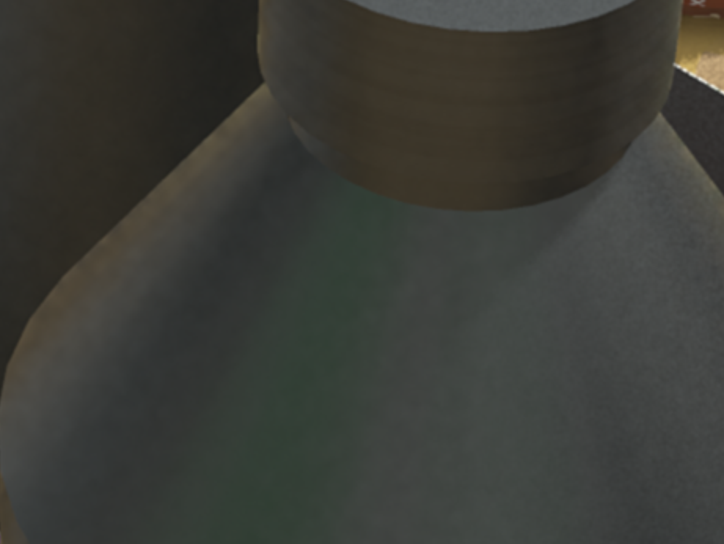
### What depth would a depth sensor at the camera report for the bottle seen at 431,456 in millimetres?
260

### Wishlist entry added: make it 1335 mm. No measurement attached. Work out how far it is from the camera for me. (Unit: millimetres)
260

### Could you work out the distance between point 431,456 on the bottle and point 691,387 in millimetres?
21

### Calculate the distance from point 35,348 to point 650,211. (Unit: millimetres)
53

